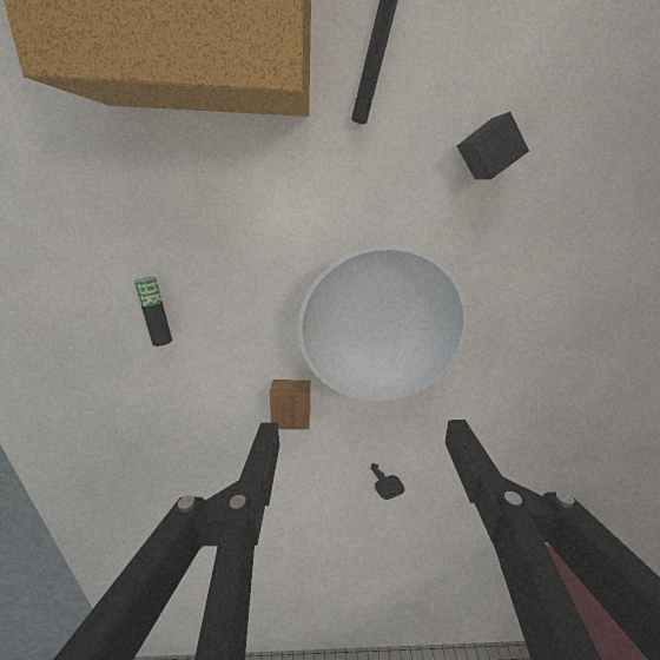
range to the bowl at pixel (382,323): 26 centimeters
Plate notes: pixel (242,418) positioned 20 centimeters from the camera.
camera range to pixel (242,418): 20 centimeters
